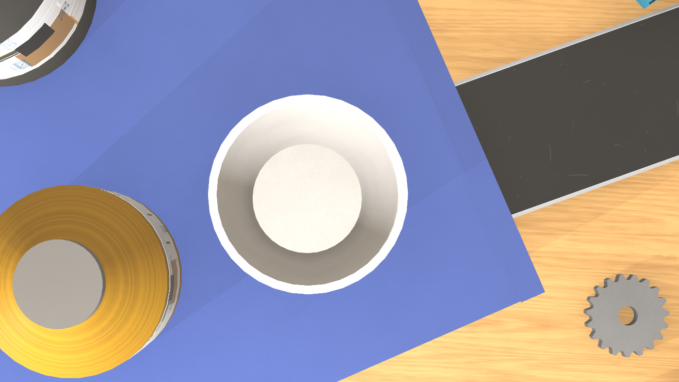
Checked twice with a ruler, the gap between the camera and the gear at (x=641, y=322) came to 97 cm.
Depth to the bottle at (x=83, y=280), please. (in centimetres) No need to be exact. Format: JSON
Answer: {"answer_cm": 63}
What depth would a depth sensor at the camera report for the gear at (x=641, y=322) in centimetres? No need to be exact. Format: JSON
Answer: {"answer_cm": 97}
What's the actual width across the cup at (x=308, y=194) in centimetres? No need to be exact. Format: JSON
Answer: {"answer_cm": 6}
